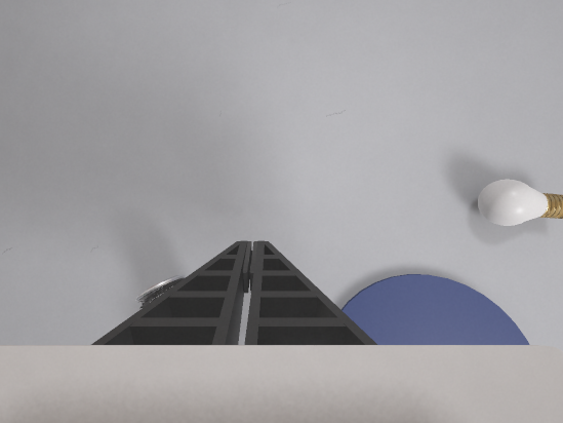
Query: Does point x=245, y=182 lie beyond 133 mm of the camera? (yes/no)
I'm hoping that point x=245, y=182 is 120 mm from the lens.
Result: yes
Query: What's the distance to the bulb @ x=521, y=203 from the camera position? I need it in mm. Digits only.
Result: 134
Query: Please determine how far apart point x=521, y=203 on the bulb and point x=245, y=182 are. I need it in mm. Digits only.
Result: 137
